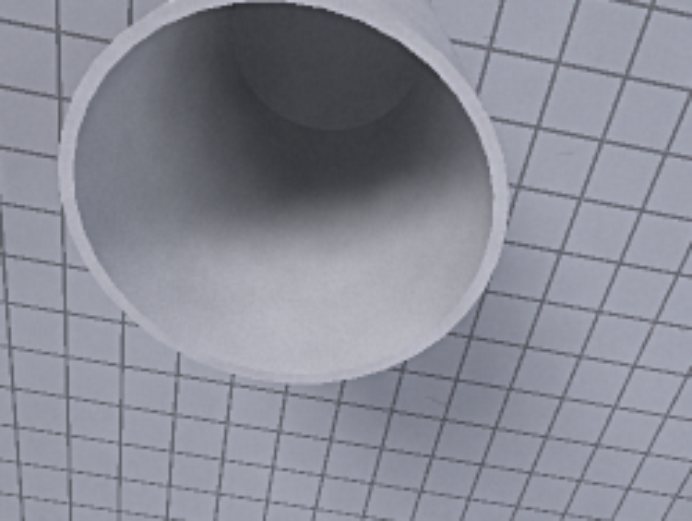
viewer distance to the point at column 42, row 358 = 350 mm
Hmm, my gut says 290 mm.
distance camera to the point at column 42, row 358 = 350 mm
